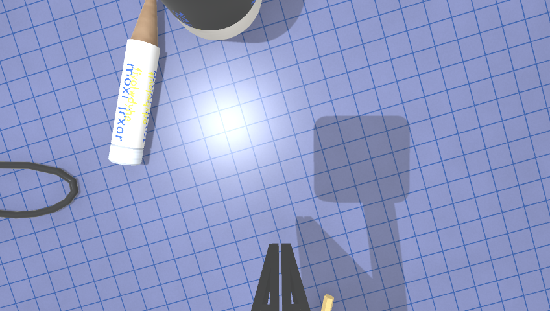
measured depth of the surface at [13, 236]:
175 millimeters
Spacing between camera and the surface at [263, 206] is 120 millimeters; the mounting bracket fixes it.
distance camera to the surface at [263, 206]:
120 millimeters
